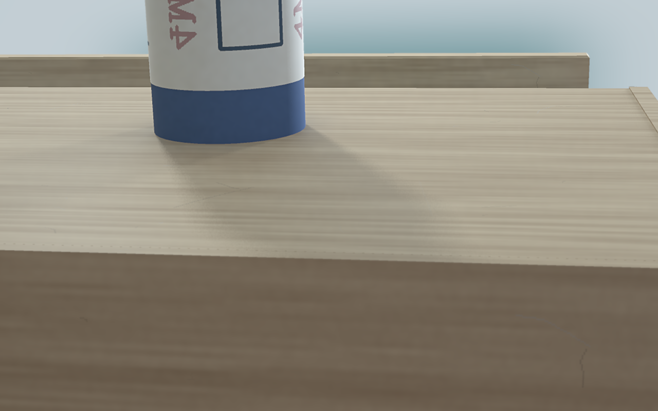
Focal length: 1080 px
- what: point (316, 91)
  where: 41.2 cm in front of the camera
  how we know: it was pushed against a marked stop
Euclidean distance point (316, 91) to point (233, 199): 15.5 cm
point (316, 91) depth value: 41.2 cm
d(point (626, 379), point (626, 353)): 0.6 cm
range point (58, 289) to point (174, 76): 11.1 cm
